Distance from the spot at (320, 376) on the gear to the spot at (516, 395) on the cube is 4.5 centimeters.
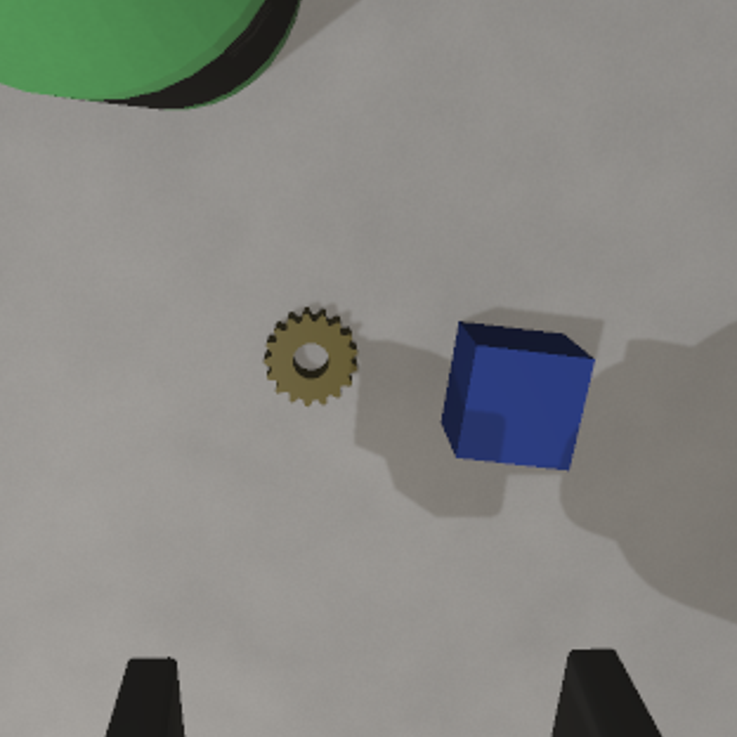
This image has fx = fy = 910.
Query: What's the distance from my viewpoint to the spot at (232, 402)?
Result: 22 centimeters
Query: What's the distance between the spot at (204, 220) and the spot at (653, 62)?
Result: 10.3 centimeters
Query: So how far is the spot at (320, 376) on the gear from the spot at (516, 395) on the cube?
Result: 4.5 centimeters
